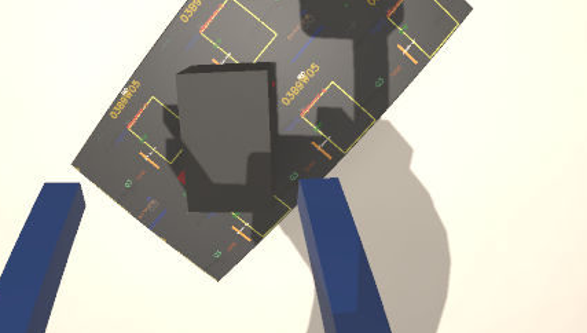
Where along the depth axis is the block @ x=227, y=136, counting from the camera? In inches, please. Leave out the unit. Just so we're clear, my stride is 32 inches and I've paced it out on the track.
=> 8
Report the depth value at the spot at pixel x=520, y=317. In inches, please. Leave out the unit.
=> 14
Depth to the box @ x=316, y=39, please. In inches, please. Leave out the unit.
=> 9
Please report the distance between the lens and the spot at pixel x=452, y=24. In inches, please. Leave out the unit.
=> 9
